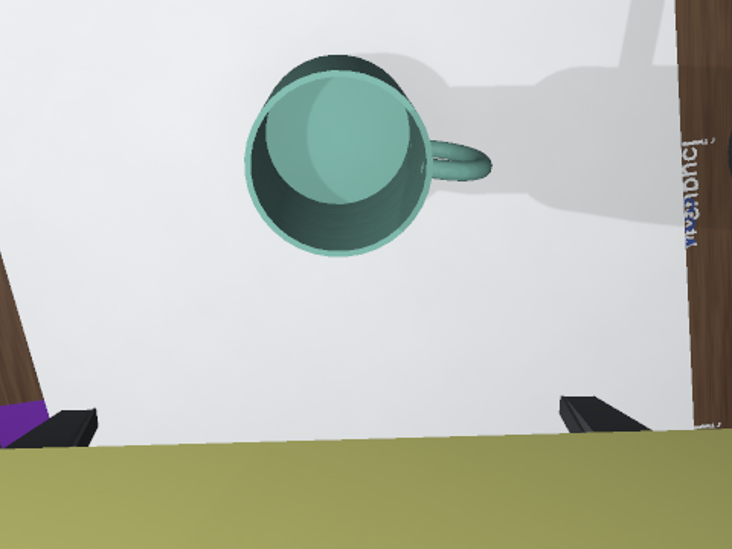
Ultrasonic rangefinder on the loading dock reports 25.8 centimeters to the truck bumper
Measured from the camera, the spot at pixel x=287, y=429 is 58 centimeters away.
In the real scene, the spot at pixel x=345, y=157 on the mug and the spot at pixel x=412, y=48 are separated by 7.4 centimeters, point to point.
